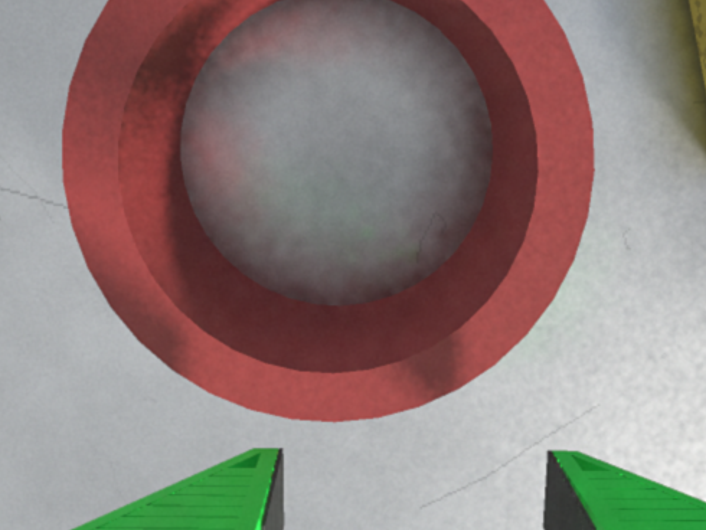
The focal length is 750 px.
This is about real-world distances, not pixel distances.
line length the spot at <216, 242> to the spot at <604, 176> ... 9.7cm
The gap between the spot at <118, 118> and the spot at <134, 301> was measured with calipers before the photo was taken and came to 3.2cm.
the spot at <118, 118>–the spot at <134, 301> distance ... 3.2cm
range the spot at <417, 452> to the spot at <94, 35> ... 12.3cm
